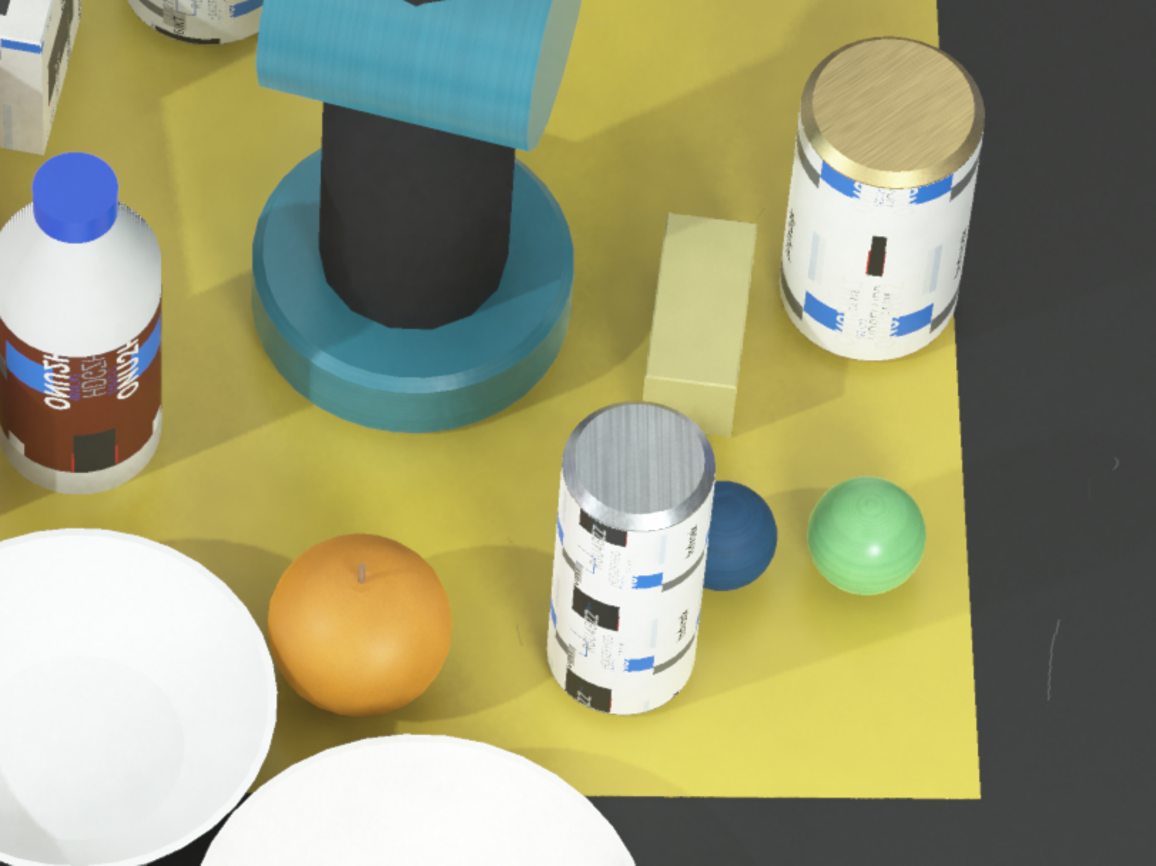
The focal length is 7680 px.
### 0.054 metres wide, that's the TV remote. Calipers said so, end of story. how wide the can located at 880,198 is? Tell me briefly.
For the can located at 880,198, the width is 0.06 metres.

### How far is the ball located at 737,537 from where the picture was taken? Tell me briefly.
The ball located at 737,537 is at a depth of 2.74 metres.

